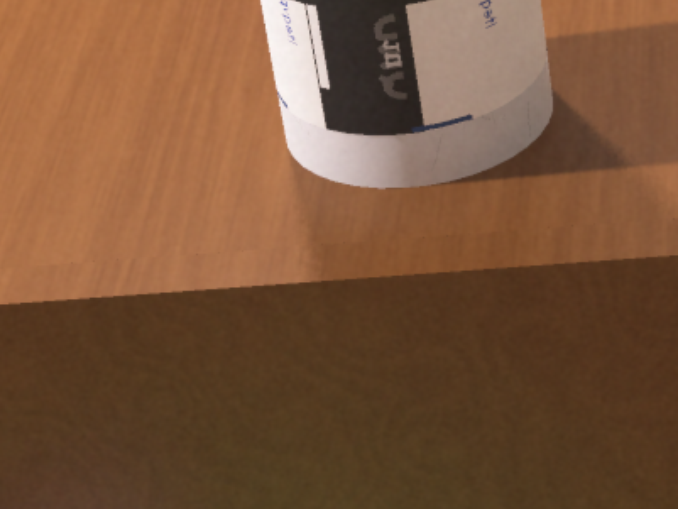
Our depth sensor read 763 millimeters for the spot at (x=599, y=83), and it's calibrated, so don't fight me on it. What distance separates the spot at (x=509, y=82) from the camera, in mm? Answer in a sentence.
The depth at the spot at (x=509, y=82) is 729 millimeters.
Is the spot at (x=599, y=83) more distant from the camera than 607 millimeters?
yes
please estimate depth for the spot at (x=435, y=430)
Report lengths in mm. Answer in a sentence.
The range from the camera to the spot at (x=435, y=430) is 722 millimeters.
